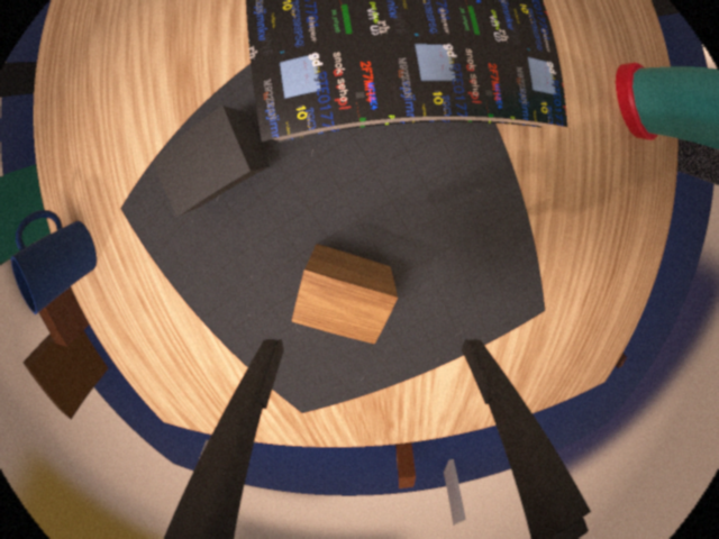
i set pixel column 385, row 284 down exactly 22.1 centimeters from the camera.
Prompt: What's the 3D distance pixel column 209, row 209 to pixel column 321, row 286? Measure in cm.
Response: about 15.2 cm

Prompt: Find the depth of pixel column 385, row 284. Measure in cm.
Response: 22.1 cm

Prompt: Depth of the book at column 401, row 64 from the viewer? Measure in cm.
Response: about 14.1 cm

